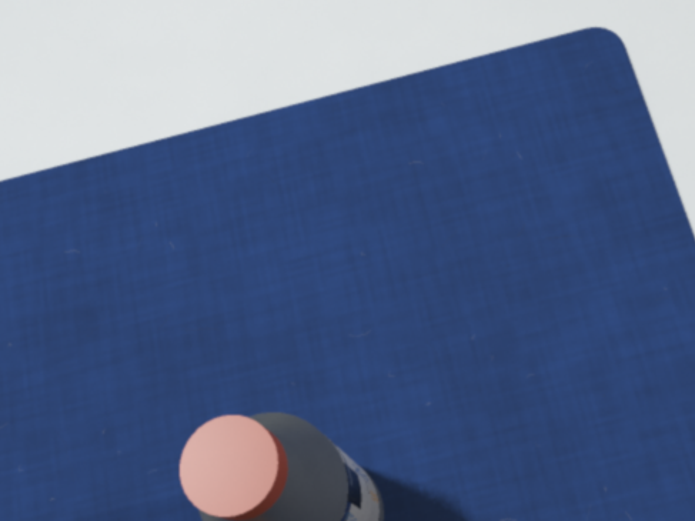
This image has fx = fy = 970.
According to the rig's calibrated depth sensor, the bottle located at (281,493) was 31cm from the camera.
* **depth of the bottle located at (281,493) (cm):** 31
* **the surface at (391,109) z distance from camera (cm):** 51
